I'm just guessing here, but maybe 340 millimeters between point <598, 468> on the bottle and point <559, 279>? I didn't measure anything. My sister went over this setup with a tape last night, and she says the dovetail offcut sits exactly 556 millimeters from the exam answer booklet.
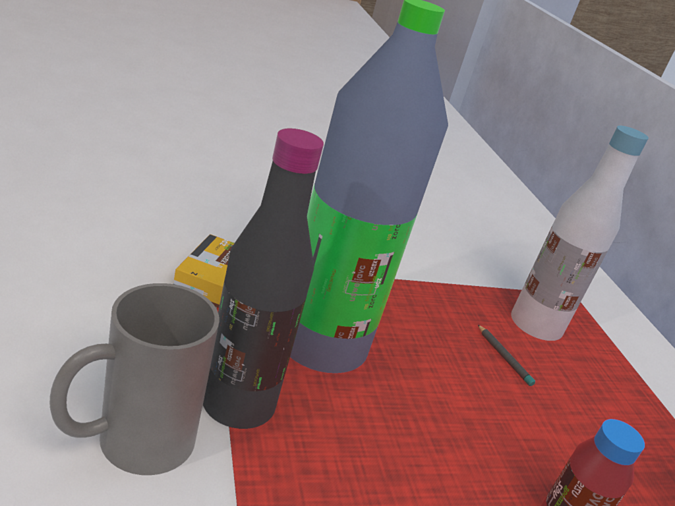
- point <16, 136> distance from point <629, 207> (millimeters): 990
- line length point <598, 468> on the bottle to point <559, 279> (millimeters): 259
